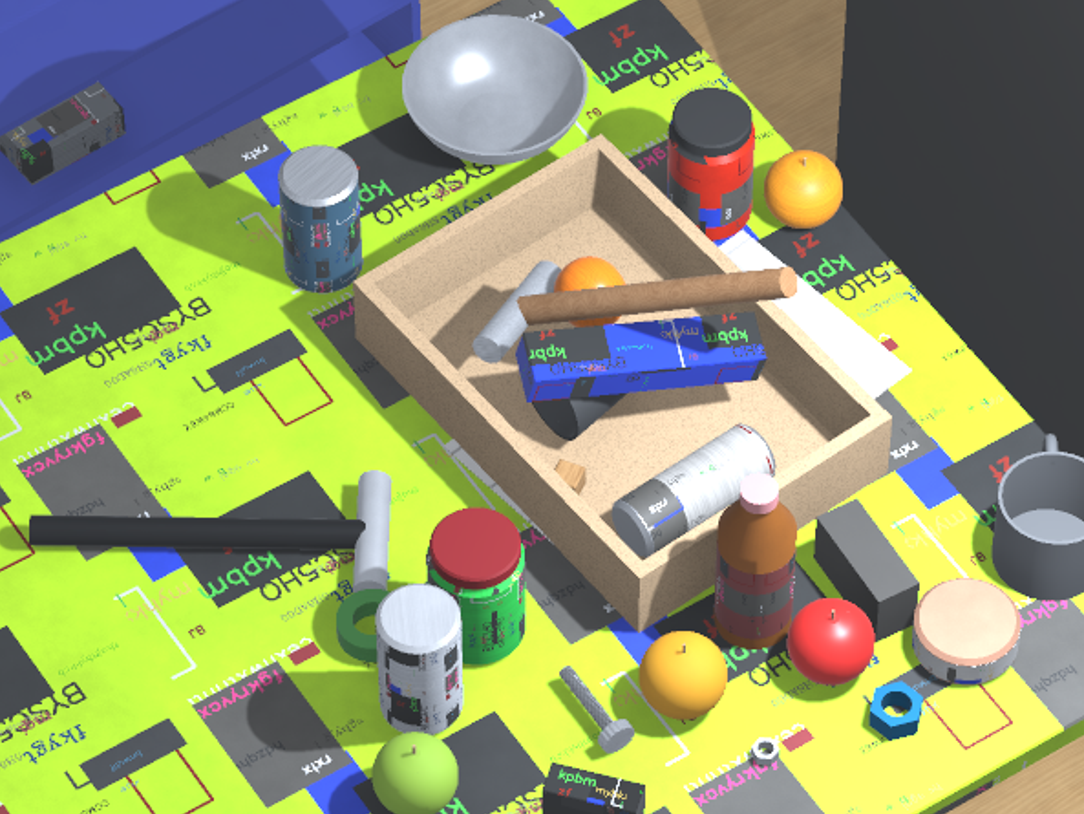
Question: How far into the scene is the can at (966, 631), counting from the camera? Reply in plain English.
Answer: About 3.95 m from the camera.

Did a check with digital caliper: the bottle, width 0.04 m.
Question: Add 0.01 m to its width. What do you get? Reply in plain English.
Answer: Going by the figure you gave, it's 0.05 m.

